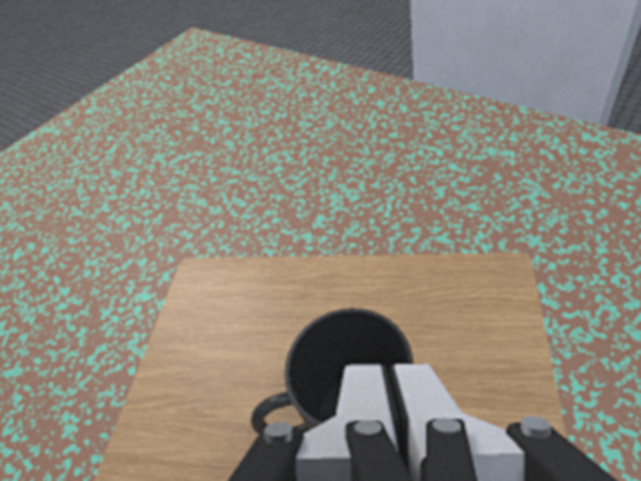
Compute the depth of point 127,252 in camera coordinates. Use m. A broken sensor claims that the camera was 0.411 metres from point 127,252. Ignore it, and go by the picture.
0.571 metres.
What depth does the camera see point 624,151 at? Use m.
0.521 metres.
